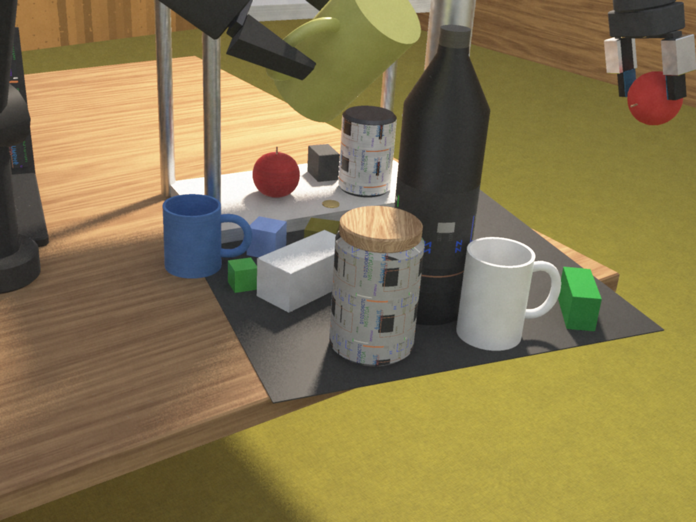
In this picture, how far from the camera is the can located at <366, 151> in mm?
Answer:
1210 mm
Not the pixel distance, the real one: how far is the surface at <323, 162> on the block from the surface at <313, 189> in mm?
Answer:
45 mm
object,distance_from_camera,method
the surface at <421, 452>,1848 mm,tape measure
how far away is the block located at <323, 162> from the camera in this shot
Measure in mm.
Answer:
1274 mm
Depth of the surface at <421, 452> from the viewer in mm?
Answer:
1848 mm
